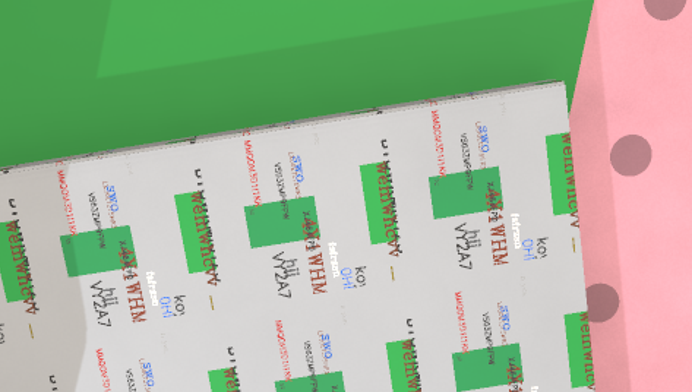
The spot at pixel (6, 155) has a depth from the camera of 31.7 centimetres.
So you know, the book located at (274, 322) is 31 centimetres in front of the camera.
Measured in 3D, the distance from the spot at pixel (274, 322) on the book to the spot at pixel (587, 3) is 14.3 centimetres.
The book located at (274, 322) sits 31 centimetres from the camera.
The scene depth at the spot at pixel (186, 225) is 30.4 centimetres.
